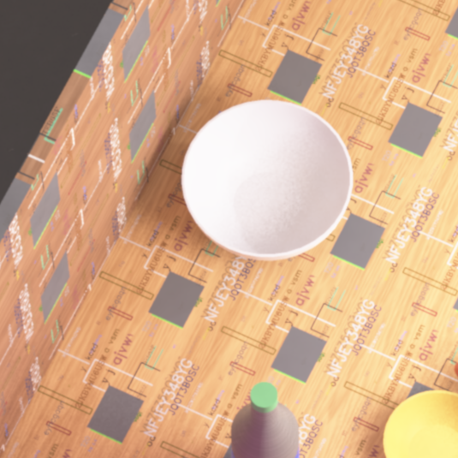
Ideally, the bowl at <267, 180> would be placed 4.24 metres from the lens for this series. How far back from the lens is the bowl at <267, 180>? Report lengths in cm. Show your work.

Real size: about 19.8 cm
Opposite edges: (182, 180), (352, 180)
Apparent size = 352 - 182 = 170 px
Focal length: about 4620 px
Distance = focal length * real size / apparent size = 4620 * 19.8 / 170 = 538.1 cm
